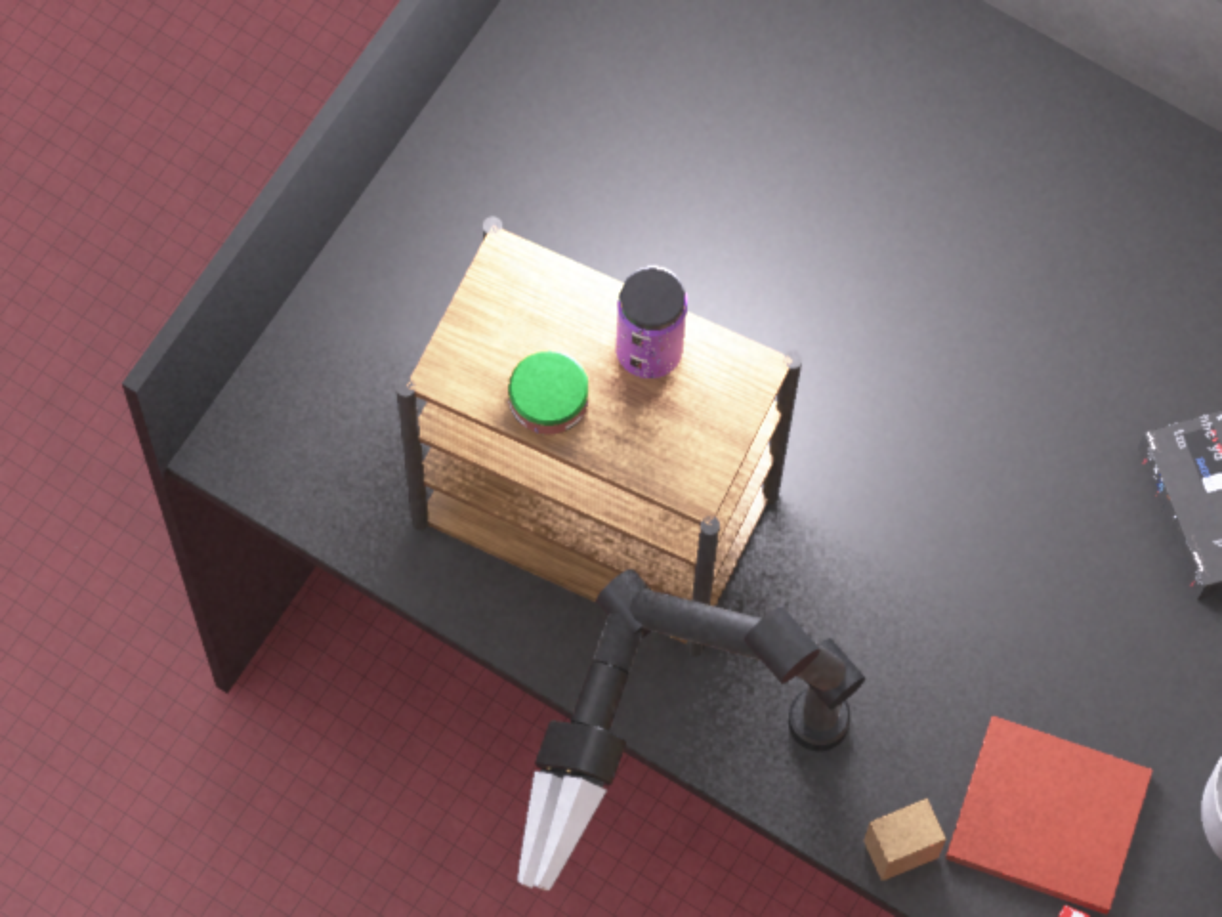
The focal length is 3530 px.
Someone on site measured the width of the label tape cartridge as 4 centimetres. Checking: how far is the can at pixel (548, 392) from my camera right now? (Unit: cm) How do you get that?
Physical size ≈ 8.4 cm
Edge pixels: (508, 392), (589, 392)
Size in the image = 589 − 508 = 81 px
Depth = focal length × physical size ÷ size in the image = 3530 × 8.4 ÷ 81 = 366.1 cm
